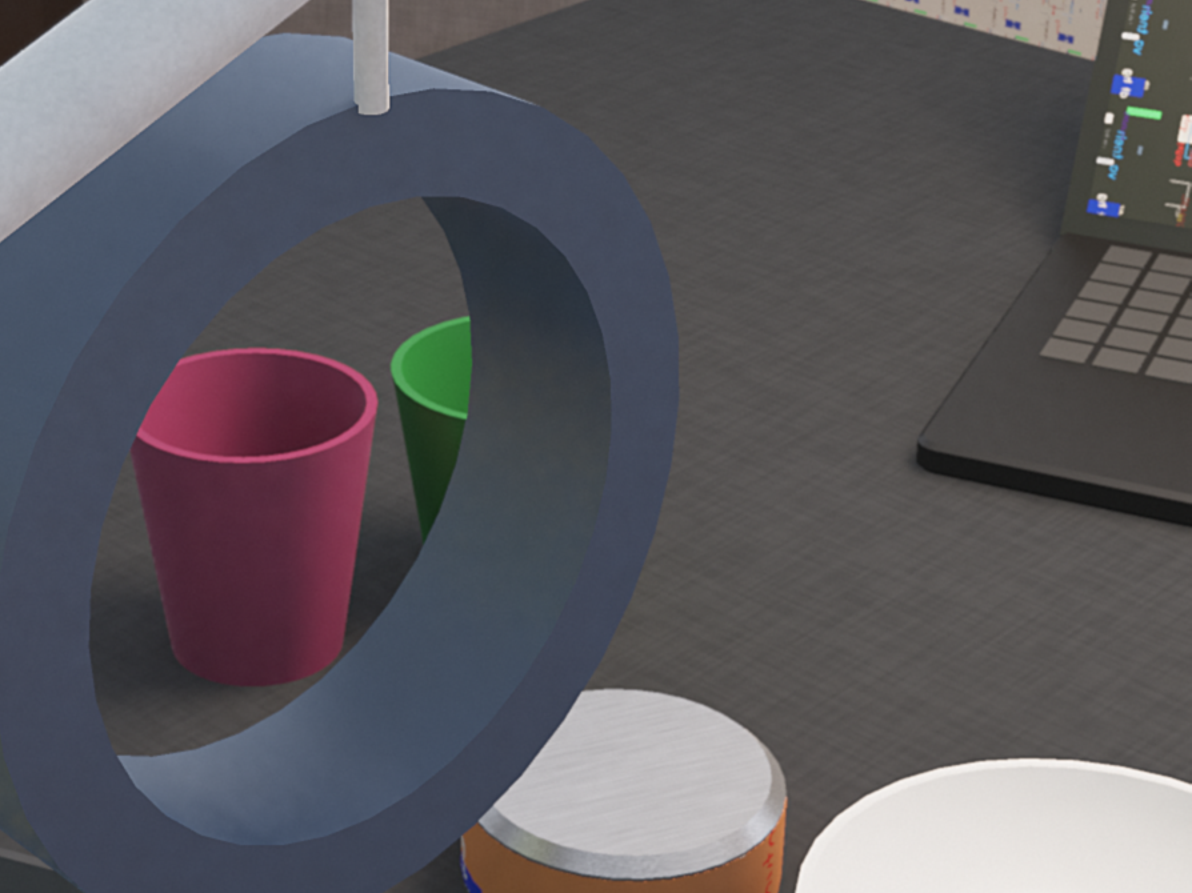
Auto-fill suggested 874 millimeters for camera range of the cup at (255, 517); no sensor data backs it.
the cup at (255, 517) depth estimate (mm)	785
